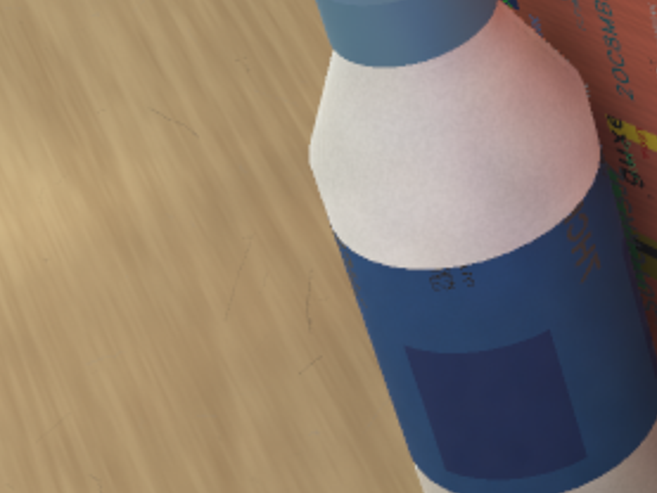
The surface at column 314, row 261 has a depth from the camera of 63.4cm.
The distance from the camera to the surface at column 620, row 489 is 54.2cm.
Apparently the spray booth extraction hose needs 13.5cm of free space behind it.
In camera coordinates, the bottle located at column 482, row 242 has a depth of 50cm.
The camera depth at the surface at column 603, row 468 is 53.7cm.
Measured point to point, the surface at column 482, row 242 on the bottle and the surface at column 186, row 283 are 15.1cm apart.
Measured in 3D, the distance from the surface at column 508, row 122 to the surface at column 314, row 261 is 14.5cm.
